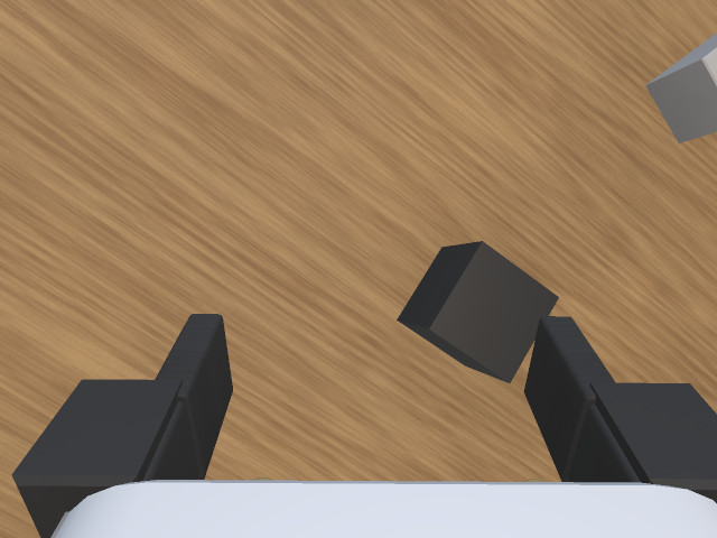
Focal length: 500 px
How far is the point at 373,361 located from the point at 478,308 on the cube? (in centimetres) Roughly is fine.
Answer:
roughly 4 cm
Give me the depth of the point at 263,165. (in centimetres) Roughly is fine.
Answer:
Around 15 cm.
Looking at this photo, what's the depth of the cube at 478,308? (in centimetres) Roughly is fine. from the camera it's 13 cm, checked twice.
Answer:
13 cm, going by the figure you gave.
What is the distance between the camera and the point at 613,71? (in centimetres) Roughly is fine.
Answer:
The camera is 17 cm from the point at 613,71.
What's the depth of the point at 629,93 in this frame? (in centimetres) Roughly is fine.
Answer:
That's 17 cm.
